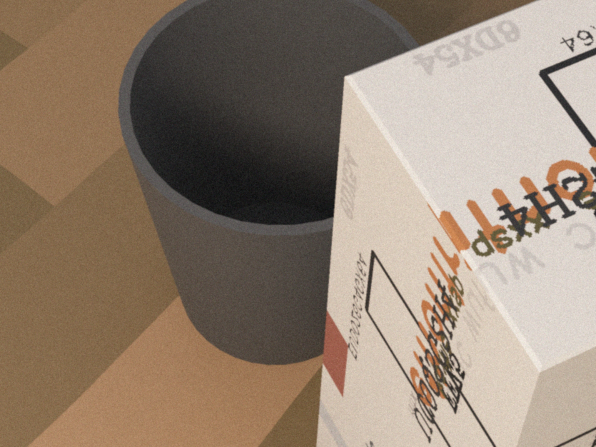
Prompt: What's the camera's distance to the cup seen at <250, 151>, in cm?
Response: 49.5 centimetres, roughly.

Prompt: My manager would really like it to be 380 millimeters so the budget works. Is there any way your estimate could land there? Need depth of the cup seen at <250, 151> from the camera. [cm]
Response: Estimated at 49.5 centimetres.

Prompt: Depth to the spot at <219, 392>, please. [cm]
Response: Roughly 48.2 centimetres from the viewpoint.

